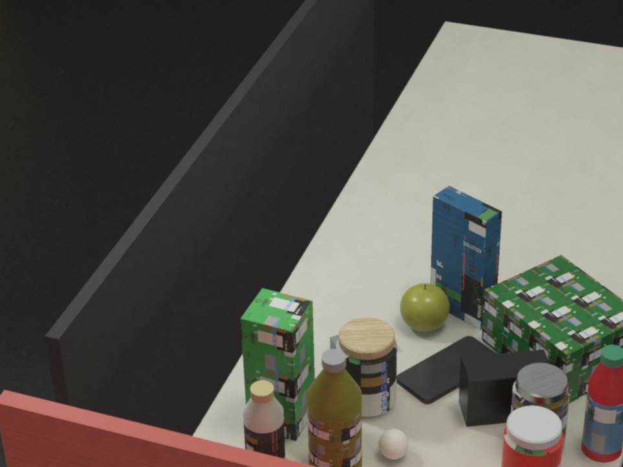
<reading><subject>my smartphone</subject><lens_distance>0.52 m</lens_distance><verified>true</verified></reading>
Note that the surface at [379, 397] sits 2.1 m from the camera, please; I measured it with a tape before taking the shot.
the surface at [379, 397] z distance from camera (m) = 2.1
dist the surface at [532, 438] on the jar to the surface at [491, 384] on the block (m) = 0.18
